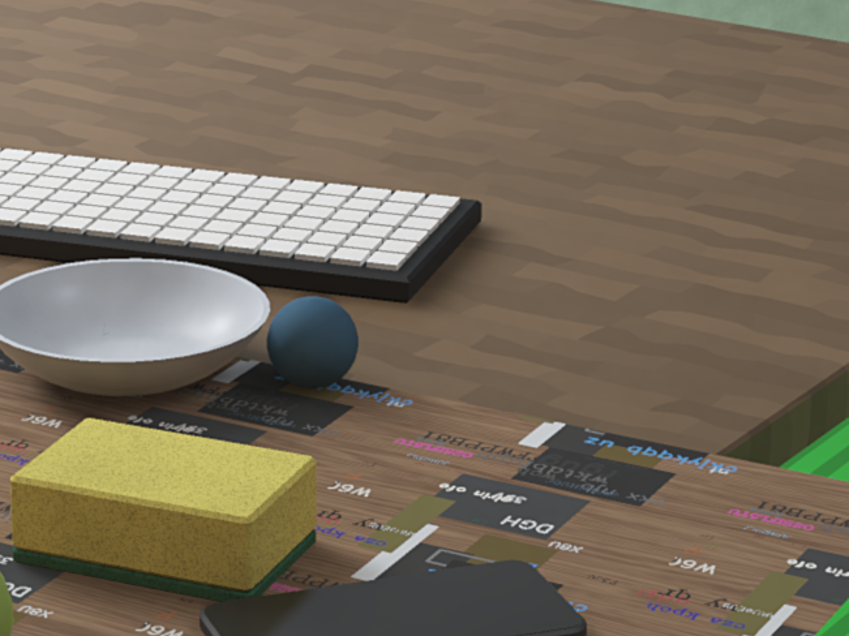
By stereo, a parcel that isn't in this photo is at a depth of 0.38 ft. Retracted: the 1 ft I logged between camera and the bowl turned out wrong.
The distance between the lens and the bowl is 5 ft.
